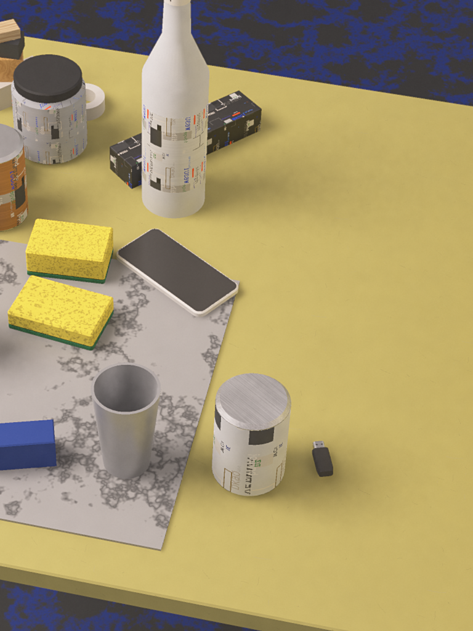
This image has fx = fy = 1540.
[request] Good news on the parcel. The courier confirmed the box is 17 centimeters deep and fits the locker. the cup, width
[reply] About 6 centimeters.
